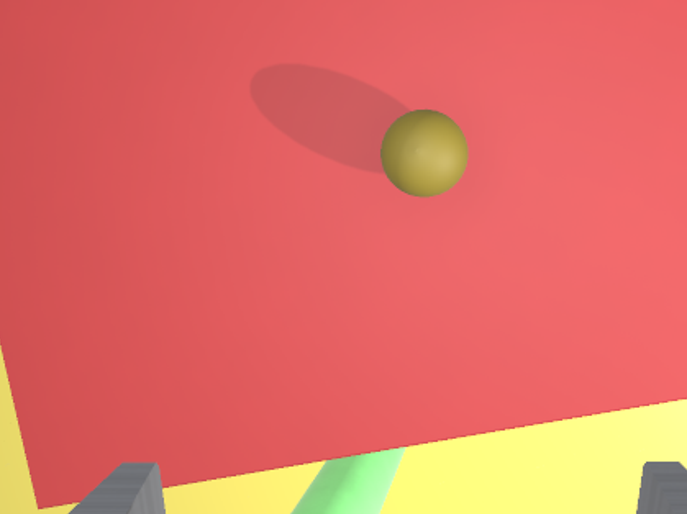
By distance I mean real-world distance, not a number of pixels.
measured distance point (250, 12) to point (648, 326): 352 mm
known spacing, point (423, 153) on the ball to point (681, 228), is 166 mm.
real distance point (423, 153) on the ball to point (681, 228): 166 mm
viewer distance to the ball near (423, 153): 357 mm
